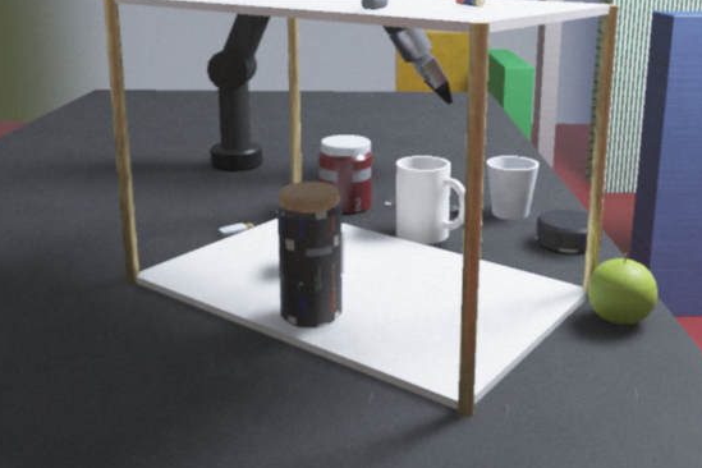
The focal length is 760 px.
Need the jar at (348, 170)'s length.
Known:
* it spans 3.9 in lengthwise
3.9 in

